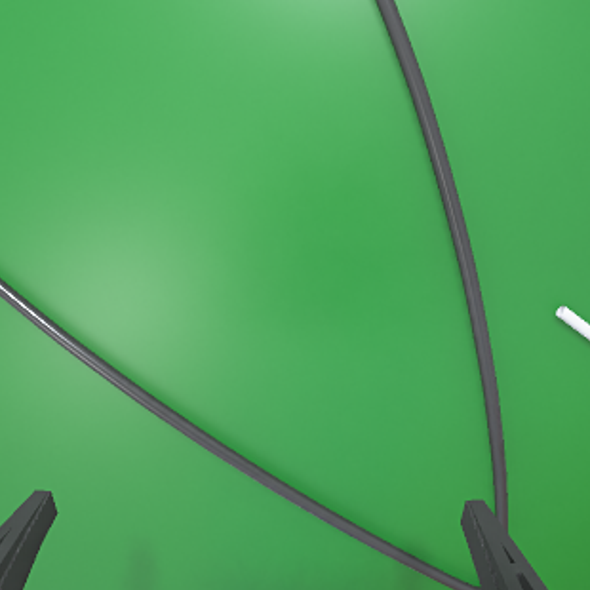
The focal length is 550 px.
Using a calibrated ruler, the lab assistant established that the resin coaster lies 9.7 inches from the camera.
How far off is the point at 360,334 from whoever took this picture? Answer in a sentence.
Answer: The distance from the camera to the point at 360,334 is 8.3 inches.
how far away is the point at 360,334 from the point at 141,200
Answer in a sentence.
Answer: A string stretched from the point at 141,200 to the point at 360,334 would measure 3.9 inches.
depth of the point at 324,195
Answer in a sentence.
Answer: The camera sees the point at 324,195 at a depth of 7.7 inches.
